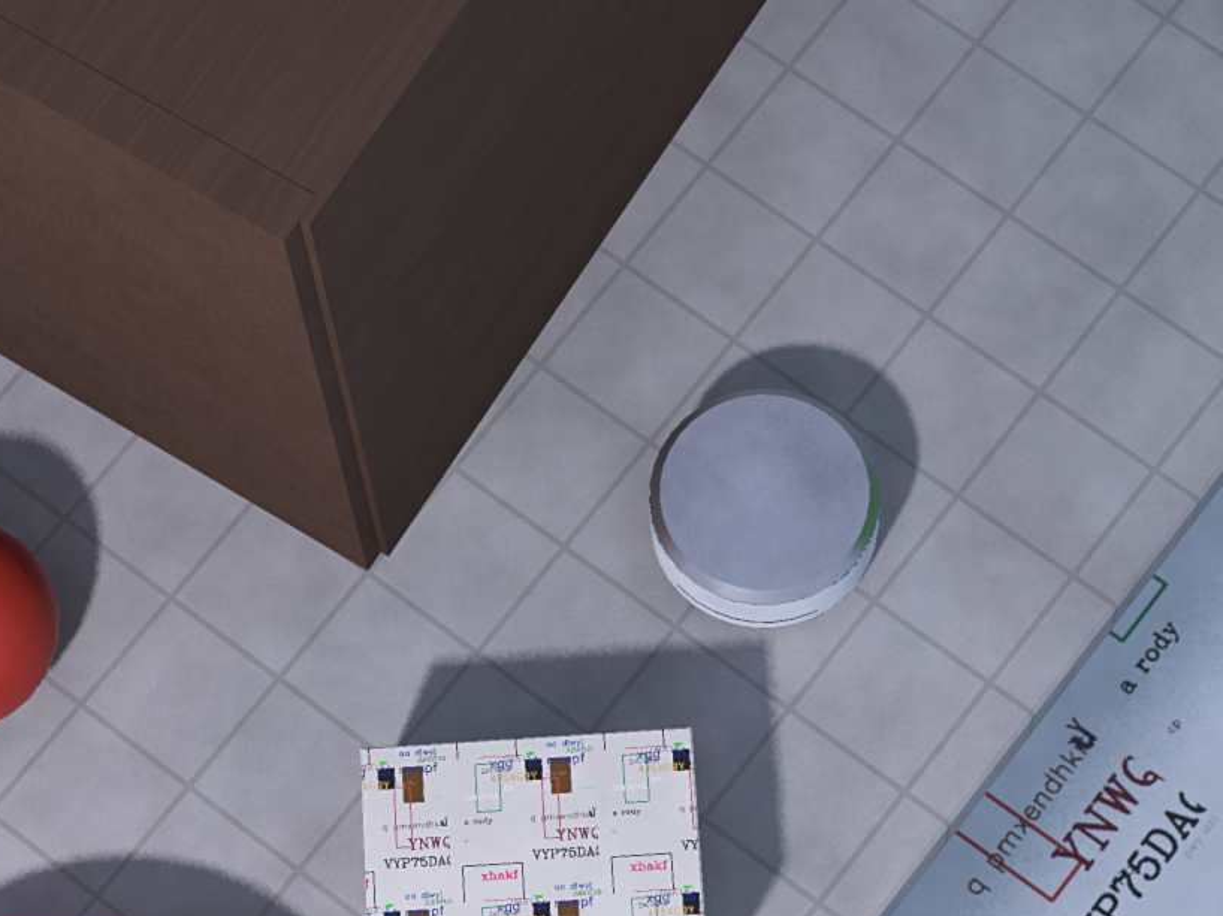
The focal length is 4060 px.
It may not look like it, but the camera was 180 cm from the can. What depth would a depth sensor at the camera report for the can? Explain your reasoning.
Depth ≈ 180.0 cm (as stated)
So the depth is 180.0 cm.
